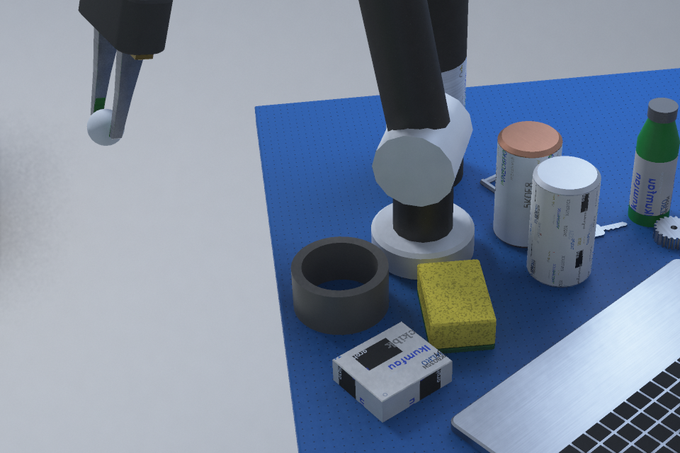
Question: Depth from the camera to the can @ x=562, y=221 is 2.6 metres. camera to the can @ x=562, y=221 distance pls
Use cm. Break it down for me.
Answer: Distance from the camera = 260.0 cm (given)
There's nothing to calculate: the depth is 260.0 cm.
